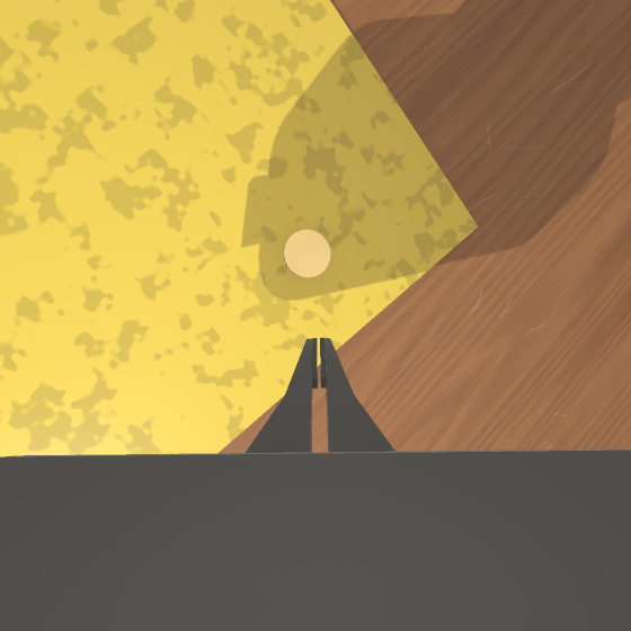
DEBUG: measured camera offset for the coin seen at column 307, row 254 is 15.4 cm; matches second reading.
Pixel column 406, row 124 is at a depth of 16.4 cm.
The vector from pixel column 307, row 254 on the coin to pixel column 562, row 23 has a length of 18.5 cm.
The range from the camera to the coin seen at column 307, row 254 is 15.4 cm.
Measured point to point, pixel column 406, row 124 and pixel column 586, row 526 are 16.9 cm apart.
